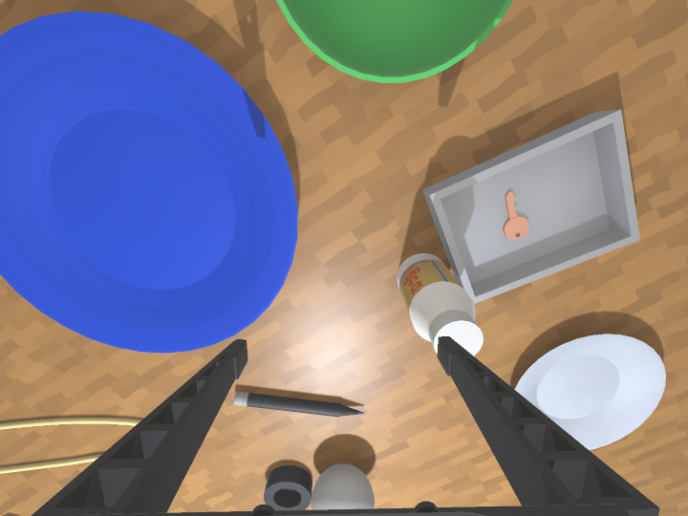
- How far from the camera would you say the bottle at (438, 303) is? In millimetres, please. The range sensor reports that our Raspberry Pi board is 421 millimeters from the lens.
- about 211 millimeters
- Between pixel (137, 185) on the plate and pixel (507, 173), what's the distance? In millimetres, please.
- about 291 millimeters
